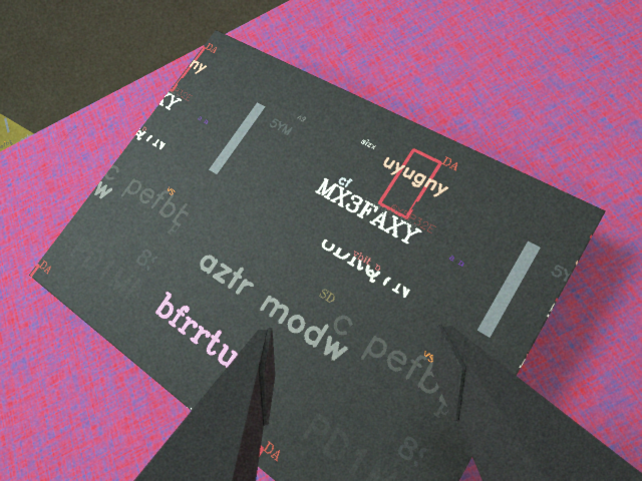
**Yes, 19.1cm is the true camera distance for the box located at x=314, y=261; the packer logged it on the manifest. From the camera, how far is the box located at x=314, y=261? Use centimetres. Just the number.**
19.1

